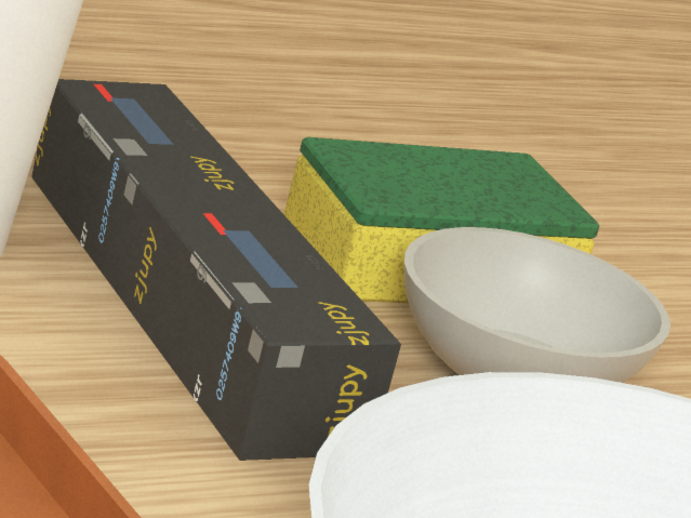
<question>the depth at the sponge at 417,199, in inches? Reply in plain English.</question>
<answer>It's 30.8 inches away.</answer>
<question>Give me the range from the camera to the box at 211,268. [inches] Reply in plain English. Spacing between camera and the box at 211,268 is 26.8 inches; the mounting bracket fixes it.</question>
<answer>The depth is 26.8 inches.</answer>
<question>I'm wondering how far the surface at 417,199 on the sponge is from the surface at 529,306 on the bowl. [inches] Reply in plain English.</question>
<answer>It comes to 2.1 inches.</answer>
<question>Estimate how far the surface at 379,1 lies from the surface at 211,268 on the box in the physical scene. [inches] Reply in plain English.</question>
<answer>Straight line: 17.4 inches.</answer>
